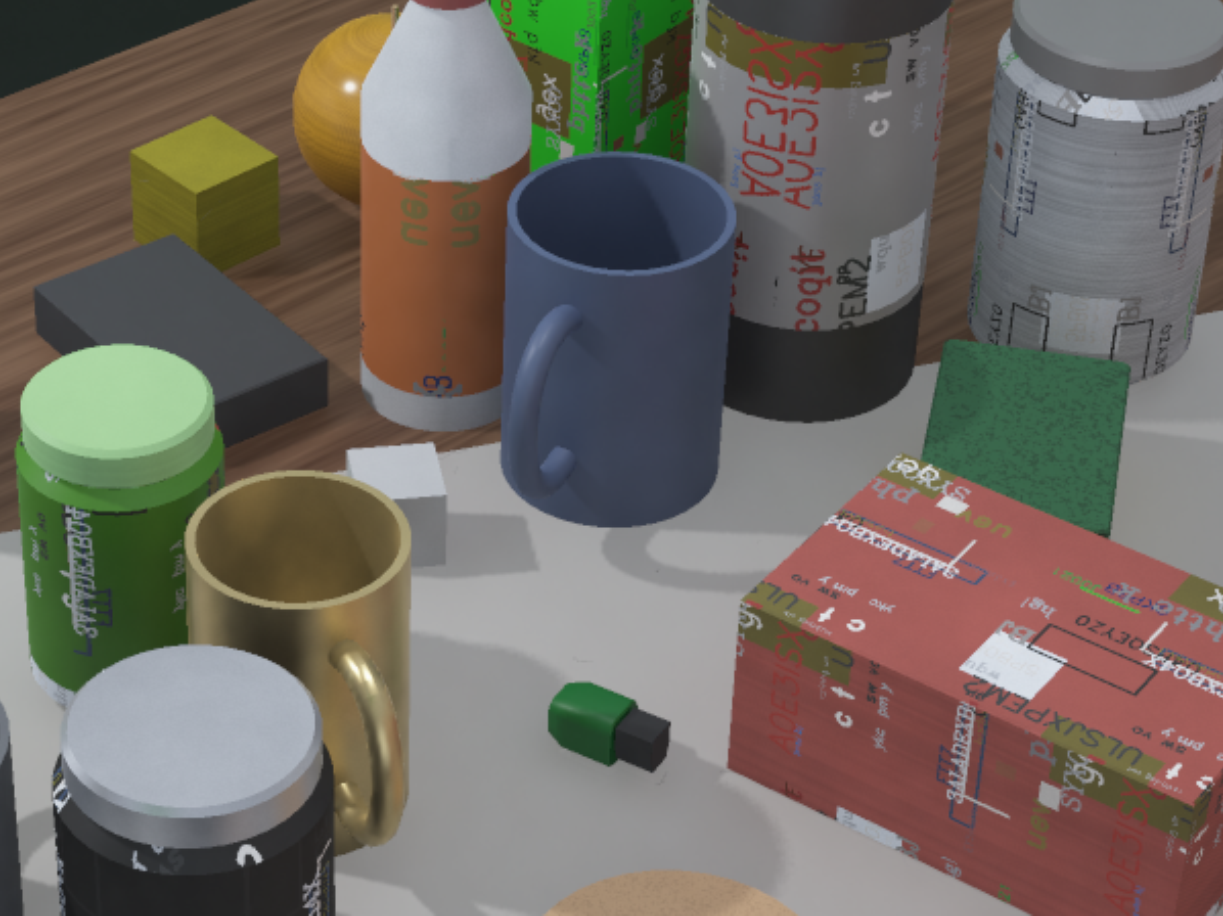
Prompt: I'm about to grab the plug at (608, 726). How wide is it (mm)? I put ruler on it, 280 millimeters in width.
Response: It looks closer to 21 millimeters, so I'd double-check that 280 millimeters.

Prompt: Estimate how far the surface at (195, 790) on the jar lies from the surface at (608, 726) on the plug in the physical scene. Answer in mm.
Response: 189 millimeters

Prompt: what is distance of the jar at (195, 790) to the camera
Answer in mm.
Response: 969 millimeters

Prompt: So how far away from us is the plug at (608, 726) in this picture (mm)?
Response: 1115 millimeters

